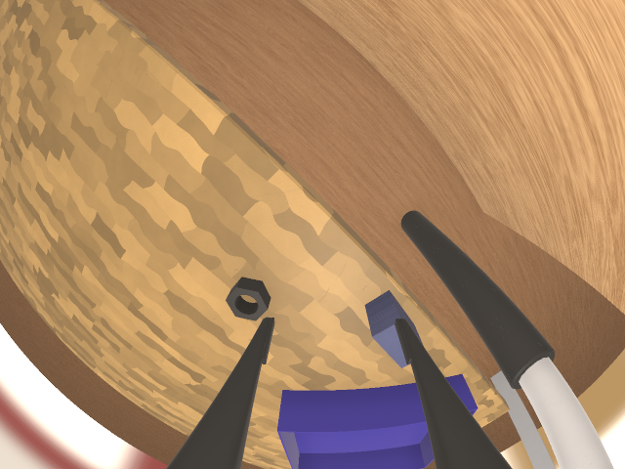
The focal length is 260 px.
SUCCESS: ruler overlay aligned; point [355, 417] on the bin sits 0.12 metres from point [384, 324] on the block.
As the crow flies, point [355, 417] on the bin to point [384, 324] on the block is 0.12 metres.
